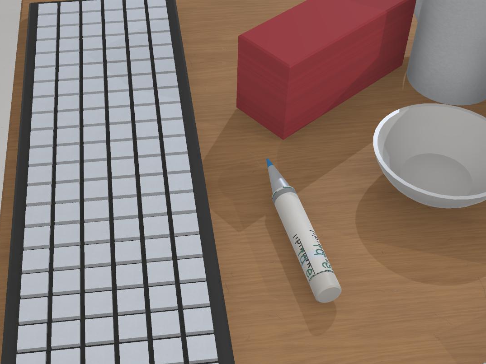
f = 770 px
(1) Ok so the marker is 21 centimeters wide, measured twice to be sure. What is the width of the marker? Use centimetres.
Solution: 21 centimeters can't be right. It looks like about 1.6 centimeters.
